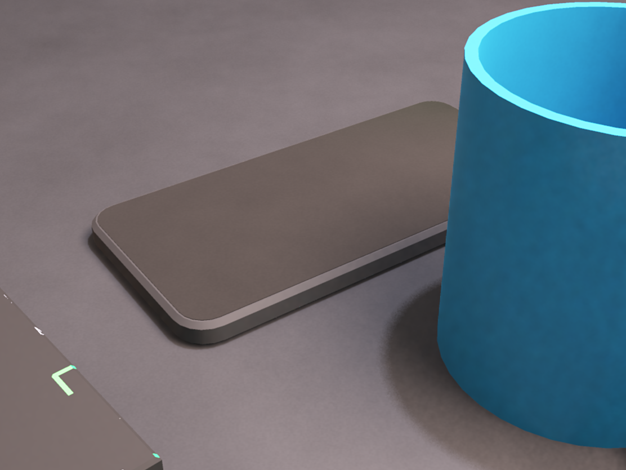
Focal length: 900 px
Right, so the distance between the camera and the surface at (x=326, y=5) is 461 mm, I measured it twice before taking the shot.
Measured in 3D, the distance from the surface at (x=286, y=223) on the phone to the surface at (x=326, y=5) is 215 mm.
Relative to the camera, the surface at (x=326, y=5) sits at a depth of 461 mm.
